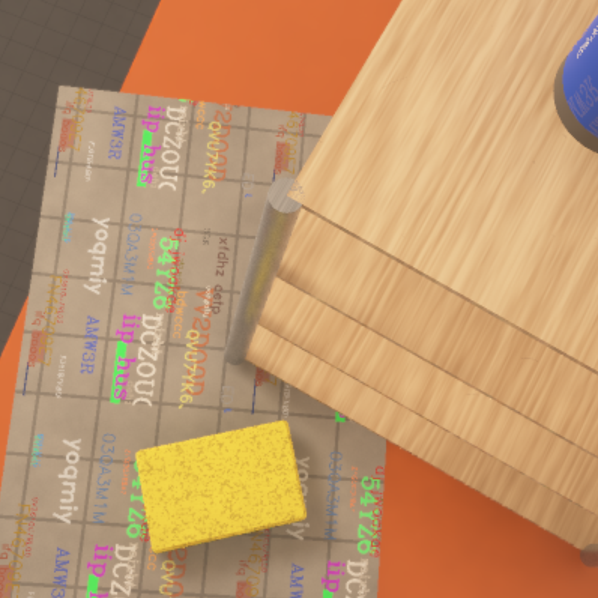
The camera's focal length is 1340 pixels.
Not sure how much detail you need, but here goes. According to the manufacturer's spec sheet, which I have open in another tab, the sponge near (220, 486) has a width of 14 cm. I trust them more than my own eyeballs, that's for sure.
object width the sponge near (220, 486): 14 cm
